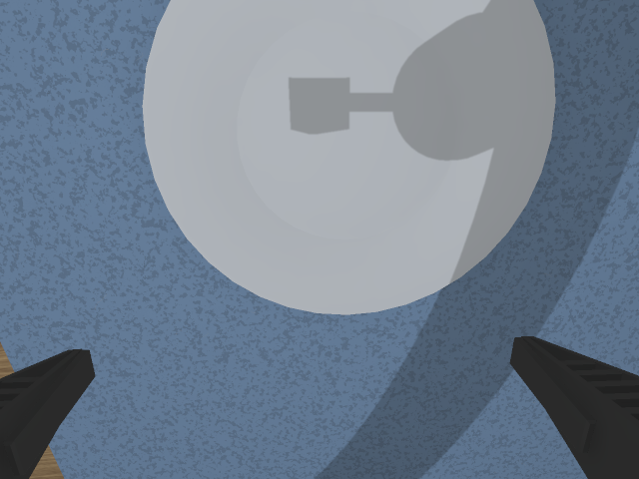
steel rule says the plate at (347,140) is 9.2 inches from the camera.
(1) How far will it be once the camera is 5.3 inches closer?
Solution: 3.9 inches
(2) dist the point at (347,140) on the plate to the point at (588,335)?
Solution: 8.8 inches
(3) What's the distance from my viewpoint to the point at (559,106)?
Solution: 9.2 inches
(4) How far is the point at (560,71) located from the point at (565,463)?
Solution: 12.2 inches
